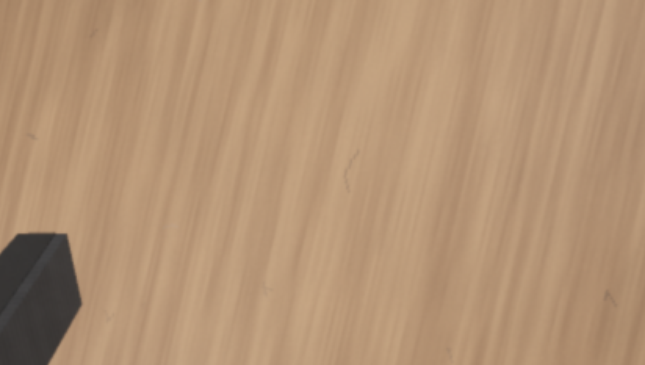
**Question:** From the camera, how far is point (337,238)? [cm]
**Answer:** 24.1 cm

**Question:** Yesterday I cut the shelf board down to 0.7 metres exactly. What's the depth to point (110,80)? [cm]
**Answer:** 26.8 cm

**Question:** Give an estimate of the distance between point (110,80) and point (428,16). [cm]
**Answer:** 9.3 cm

